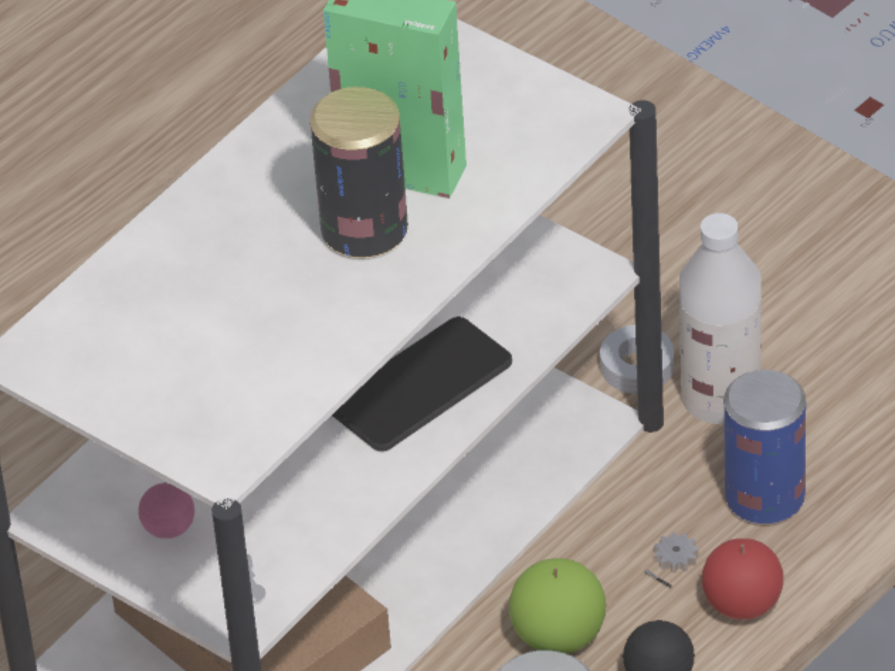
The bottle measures 0.2 feet across.
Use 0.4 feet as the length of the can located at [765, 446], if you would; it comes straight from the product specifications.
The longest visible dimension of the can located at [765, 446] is 0.4 feet.
